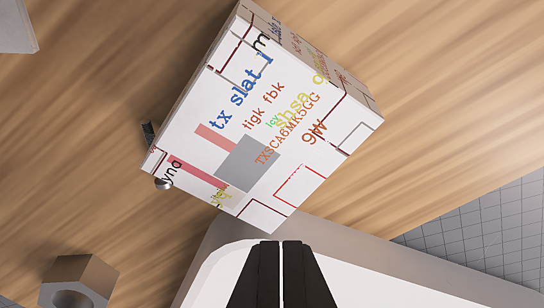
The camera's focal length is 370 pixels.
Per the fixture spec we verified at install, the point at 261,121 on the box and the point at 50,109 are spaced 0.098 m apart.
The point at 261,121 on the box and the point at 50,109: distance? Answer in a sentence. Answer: Taking depth into account, the point at 261,121 on the box and the point at 50,109 are 0.098 m apart.
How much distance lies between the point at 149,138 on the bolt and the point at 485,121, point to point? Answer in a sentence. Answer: The segment joining the point at 149,138 on the bolt and the point at 485,121 has a length of 0.147 m.
